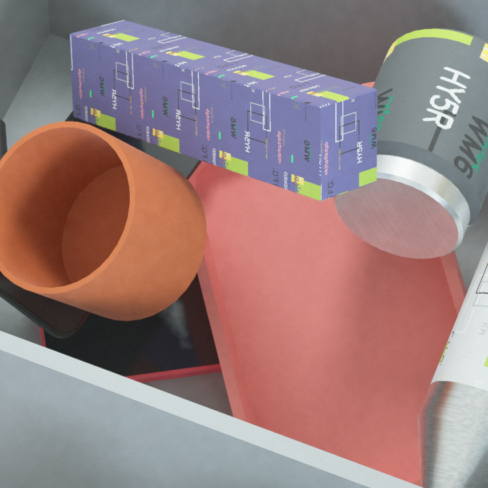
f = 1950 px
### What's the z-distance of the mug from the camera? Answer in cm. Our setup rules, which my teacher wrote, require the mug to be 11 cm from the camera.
approximately 102.9 cm

